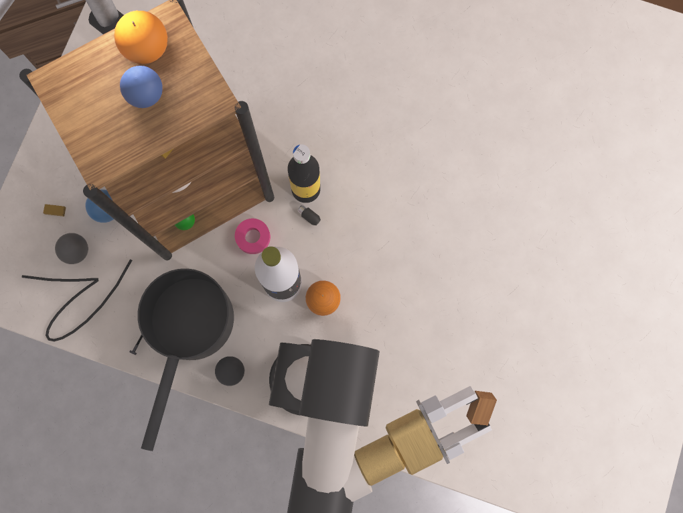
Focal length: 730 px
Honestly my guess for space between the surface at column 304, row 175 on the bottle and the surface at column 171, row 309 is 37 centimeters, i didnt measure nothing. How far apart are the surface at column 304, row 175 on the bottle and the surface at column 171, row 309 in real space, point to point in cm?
38.7
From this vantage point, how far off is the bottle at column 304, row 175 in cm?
134.6
